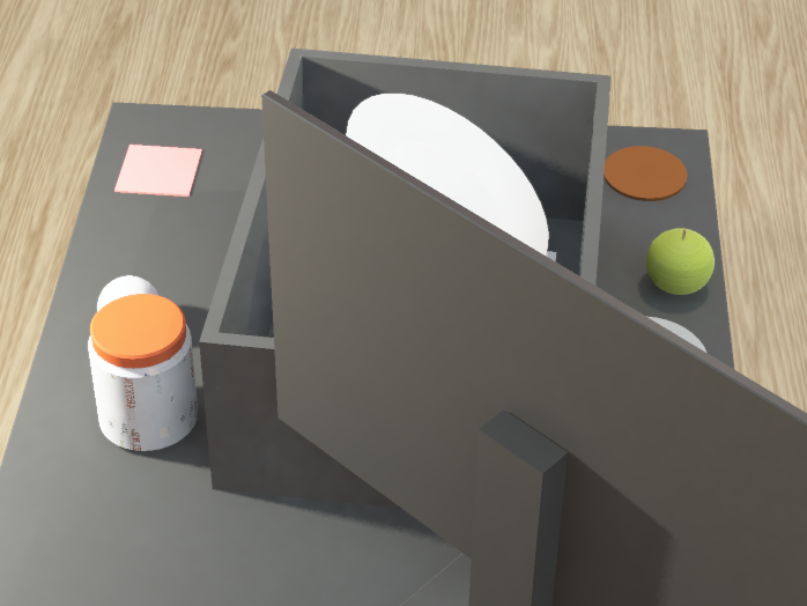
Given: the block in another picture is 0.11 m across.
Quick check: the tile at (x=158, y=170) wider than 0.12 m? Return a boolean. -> false
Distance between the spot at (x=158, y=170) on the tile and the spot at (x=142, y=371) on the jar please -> approximately 0.39 m
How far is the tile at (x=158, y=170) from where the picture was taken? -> approximately 1.8 m
